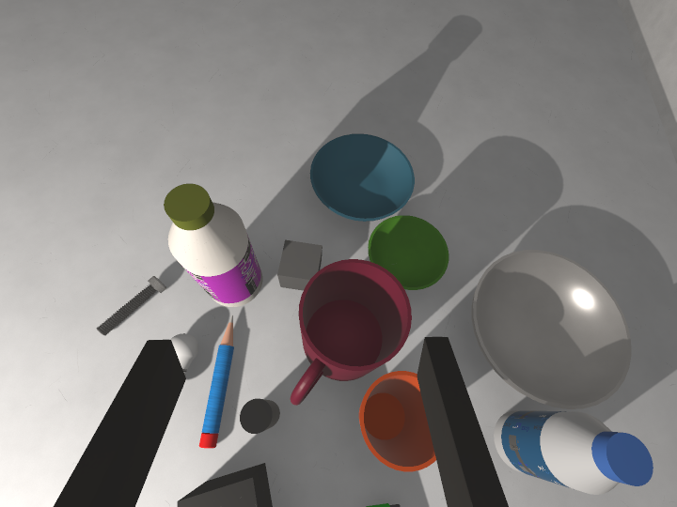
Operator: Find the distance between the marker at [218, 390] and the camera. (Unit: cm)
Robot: ~32.9 centimeters
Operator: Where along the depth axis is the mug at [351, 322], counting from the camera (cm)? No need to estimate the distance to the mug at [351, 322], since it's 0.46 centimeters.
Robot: Roughly 37.3 centimeters. The 0.46 centimeters figure must have the wrong number or unit.
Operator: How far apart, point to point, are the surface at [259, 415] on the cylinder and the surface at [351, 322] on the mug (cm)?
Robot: ~13.6 centimeters
